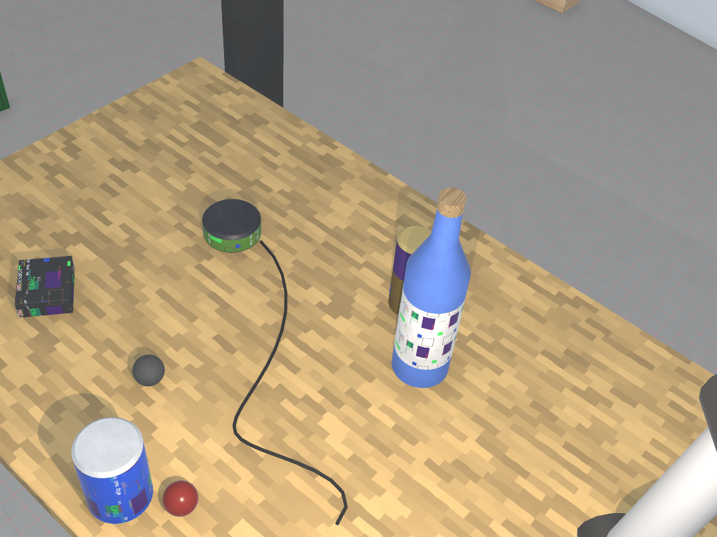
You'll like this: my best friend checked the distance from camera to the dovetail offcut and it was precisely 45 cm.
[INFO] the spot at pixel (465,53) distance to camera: 304.2 cm.
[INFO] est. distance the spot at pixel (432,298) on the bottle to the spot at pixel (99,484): 41.4 cm.
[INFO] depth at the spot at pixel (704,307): 231.2 cm.
